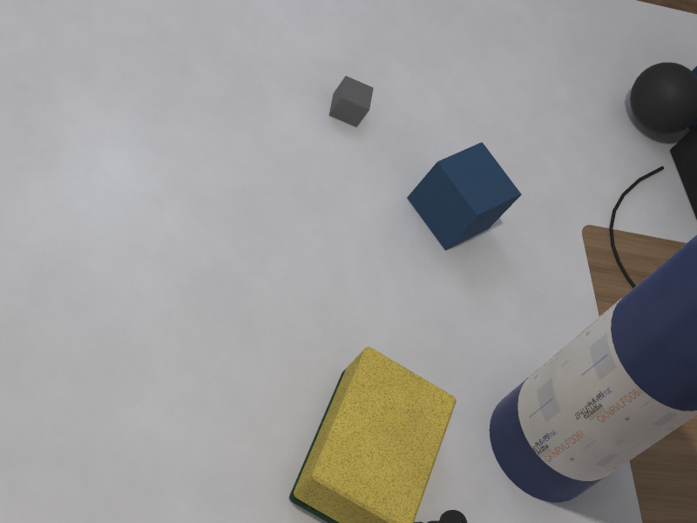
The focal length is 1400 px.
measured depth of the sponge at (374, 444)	911 mm
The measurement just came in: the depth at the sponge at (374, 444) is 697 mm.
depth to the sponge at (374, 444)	697 mm
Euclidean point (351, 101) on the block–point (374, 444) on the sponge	228 mm
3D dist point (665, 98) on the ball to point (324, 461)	391 mm
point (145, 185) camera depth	757 mm
